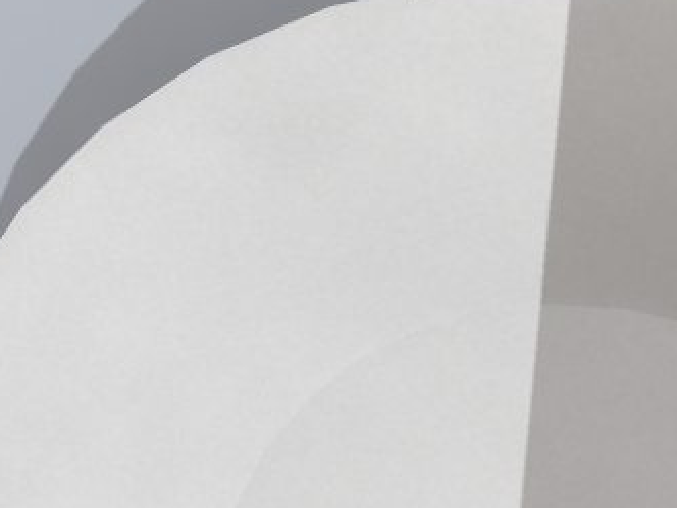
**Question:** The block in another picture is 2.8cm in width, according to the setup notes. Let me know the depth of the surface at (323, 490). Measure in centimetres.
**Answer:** 19.9cm

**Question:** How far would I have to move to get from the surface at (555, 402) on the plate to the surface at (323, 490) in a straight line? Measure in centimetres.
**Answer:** 3.2cm

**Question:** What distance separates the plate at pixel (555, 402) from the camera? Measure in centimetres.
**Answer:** 18.5cm

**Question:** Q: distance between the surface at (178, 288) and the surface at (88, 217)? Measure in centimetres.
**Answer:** 1.4cm

